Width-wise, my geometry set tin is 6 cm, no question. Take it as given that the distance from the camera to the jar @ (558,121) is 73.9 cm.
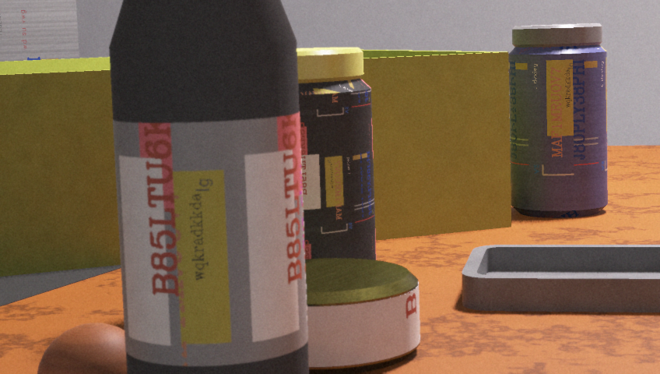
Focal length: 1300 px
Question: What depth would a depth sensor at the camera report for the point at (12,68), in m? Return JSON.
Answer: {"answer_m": 0.93}

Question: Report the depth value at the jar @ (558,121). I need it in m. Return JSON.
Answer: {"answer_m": 0.739}

